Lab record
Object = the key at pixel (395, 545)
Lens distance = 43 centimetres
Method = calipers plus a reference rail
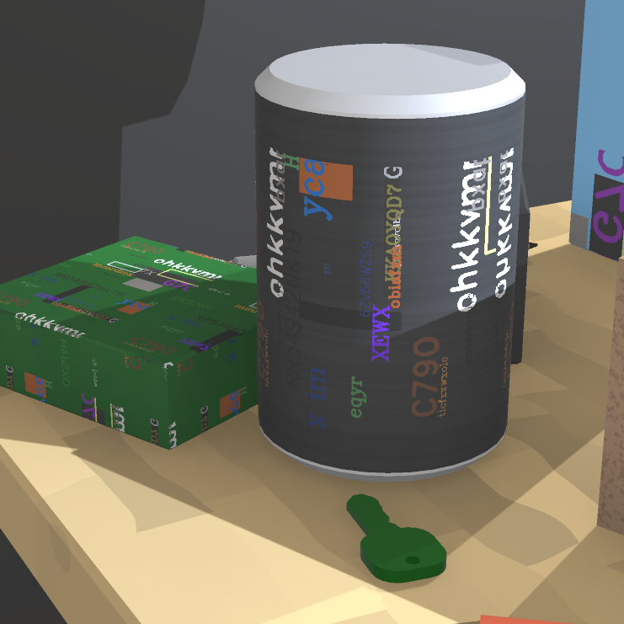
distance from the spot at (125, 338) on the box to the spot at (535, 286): 21 centimetres.
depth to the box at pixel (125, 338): 50.2 centimetres.
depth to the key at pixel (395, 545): 43 centimetres.
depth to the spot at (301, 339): 46.2 centimetres.
